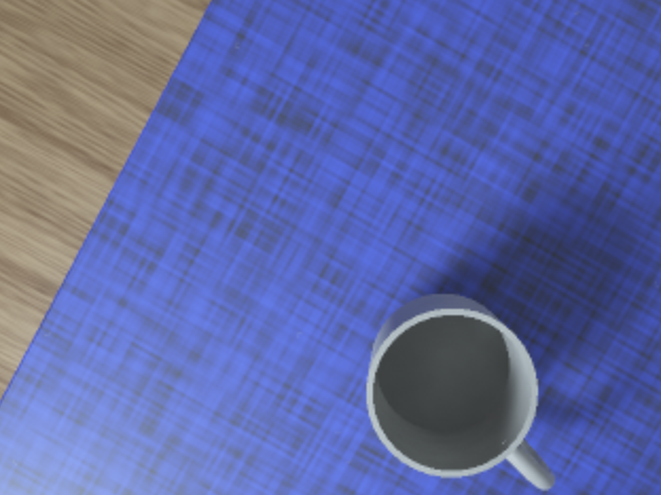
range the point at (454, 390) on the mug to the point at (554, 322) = 68 millimeters
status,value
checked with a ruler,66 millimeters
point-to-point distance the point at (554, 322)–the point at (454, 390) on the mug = 66 millimeters
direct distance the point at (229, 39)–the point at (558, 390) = 260 millimeters
